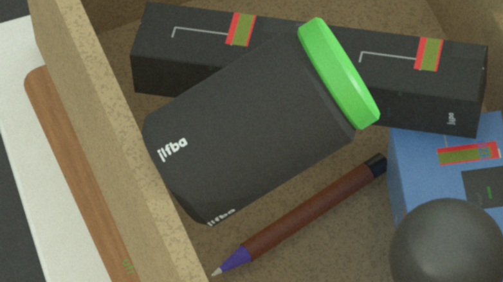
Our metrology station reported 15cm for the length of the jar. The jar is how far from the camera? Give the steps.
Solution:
Physical size ≈ 15.0 cm (from the question)
Edge pixels: (163, 181), (352, 65)
Apparent size = √((352 - 163)² + (181 - 65)²) = 222 px
Focal length ≈ 2250 px
Depth = focal length × physical size / apparent size = 2250 × 15.0 / 222 = 152.0 cm
